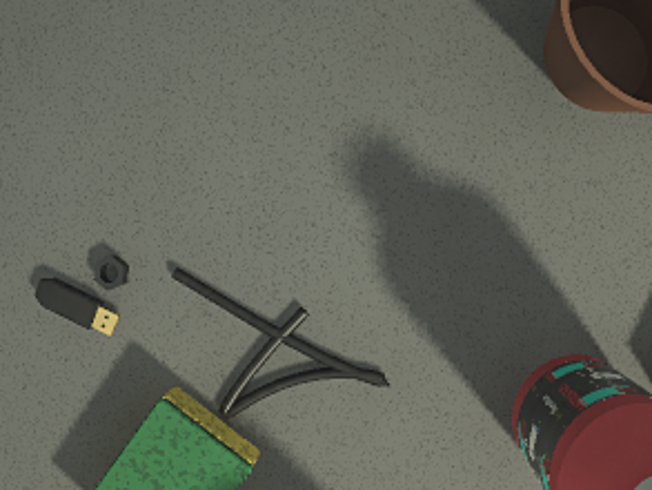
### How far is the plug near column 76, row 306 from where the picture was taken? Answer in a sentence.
In camera coordinates, the plug near column 76, row 306 has a depth of 35.3 cm.

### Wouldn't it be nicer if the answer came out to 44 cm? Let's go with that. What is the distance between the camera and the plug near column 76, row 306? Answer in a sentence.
The plug near column 76, row 306 sits 35.3 cm from the camera.

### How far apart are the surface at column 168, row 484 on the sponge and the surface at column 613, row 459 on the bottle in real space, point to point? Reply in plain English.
Straight-line distance, the surface at column 168, row 484 on the sponge to the surface at column 613, row 459 on the bottle: 21.4 cm.

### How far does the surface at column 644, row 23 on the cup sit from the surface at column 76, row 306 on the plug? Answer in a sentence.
Going straight from the surface at column 76, row 306 on the plug to the surface at column 644, row 23 on the cup covers 32.6 cm.

